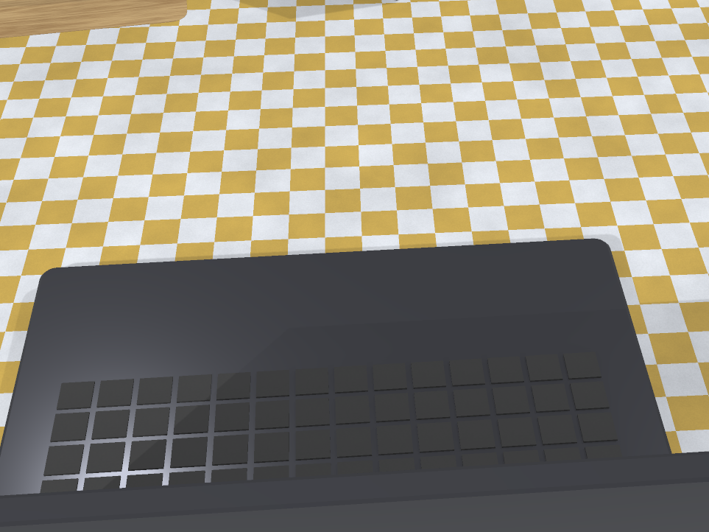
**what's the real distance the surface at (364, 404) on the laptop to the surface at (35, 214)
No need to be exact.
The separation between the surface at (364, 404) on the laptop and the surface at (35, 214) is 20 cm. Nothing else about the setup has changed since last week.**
Based on your figure, 20 cm.

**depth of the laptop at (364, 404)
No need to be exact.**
The depth is 42 cm.

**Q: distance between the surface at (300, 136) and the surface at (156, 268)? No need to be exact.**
12 cm

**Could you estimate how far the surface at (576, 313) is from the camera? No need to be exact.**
That's 45 cm.

